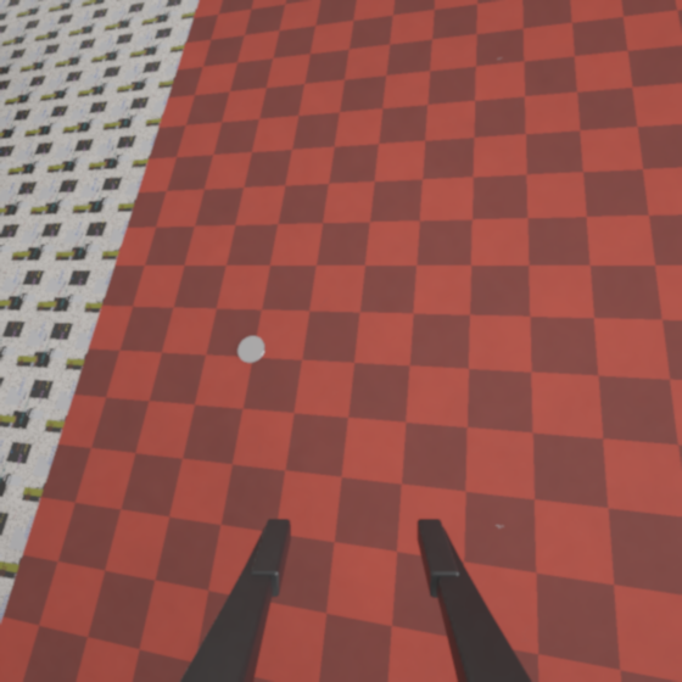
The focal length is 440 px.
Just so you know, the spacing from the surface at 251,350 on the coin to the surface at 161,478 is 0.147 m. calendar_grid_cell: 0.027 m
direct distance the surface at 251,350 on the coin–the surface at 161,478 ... 0.147 m
